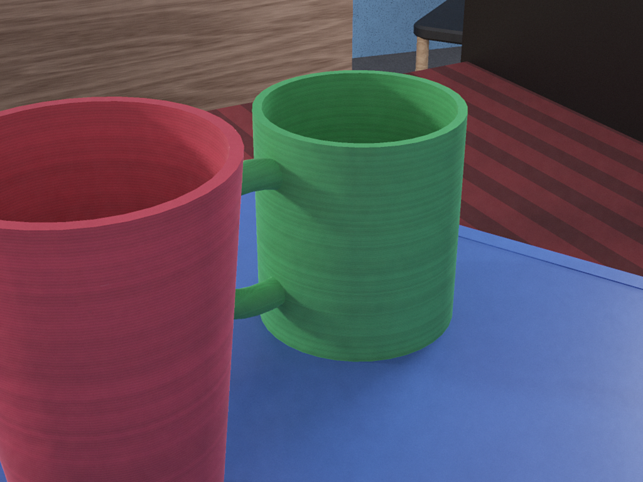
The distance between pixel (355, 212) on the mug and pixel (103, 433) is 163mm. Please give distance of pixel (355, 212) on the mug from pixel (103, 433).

163mm

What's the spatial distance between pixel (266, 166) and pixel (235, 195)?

about 136mm

